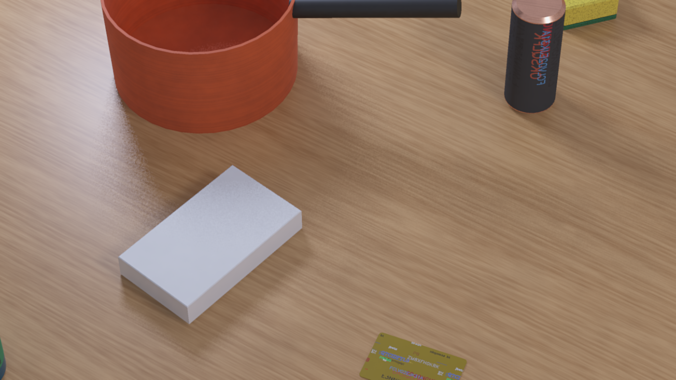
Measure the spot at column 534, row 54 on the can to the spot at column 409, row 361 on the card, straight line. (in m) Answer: Roughly 0.35 m in a straight line.
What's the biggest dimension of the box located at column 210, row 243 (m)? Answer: 0.16 m.
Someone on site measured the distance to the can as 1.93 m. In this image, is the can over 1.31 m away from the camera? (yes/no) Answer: Yes
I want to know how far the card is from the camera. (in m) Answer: The camera is 1.78 m from the card.
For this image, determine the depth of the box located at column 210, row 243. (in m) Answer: The camera is 1.84 m from the box located at column 210, row 243.
